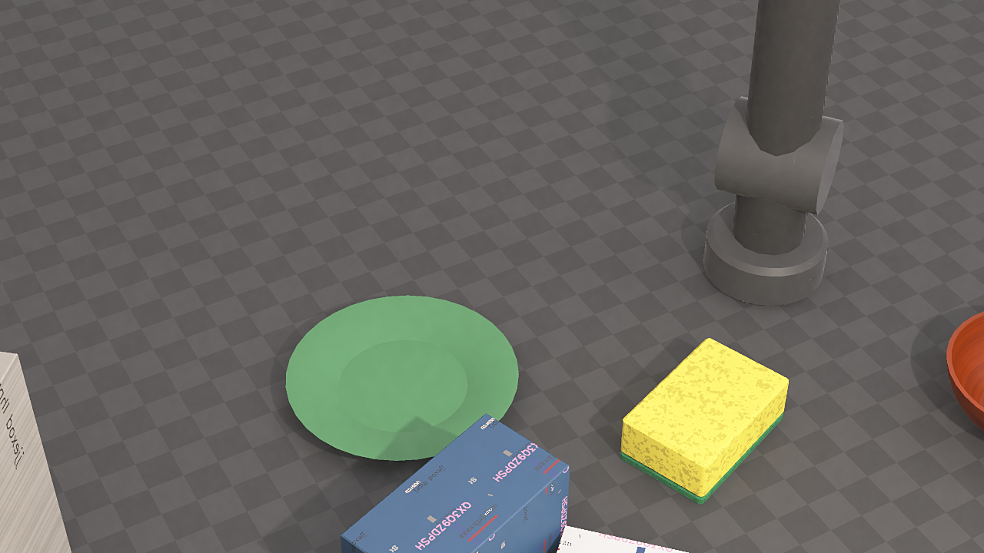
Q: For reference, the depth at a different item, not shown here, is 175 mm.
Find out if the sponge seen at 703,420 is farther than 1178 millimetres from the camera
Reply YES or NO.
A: NO.
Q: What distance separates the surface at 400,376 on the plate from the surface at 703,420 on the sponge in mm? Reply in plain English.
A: Somewhere around 206 millimetres.
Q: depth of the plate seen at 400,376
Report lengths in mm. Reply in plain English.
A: About 1076 millimetres from the camera.
